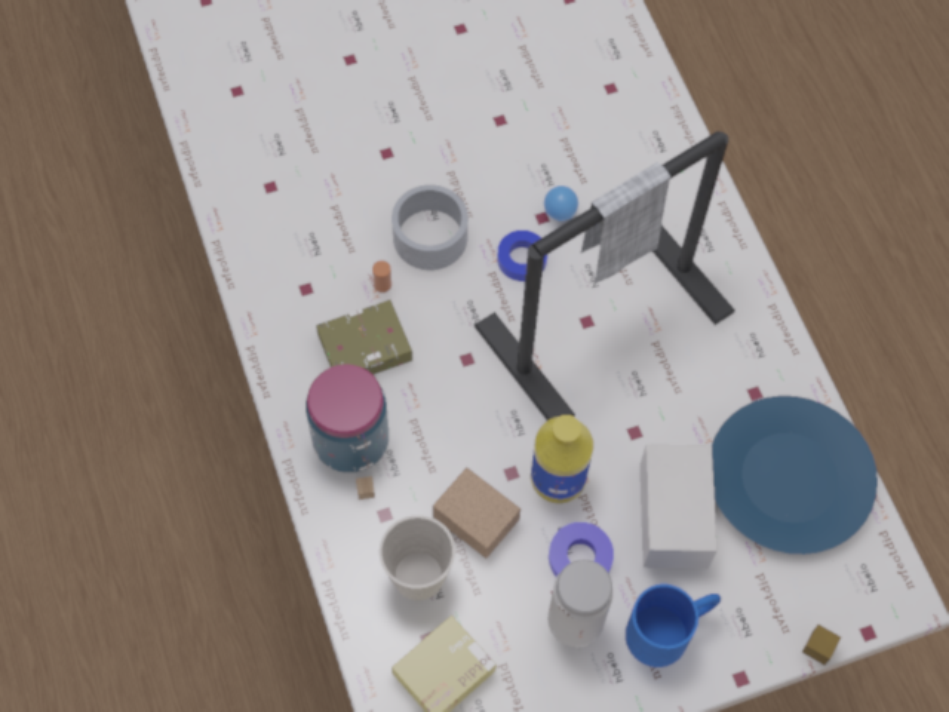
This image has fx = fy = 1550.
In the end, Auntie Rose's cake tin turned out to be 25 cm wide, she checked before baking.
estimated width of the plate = 18 cm
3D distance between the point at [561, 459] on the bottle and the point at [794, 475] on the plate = 29 cm
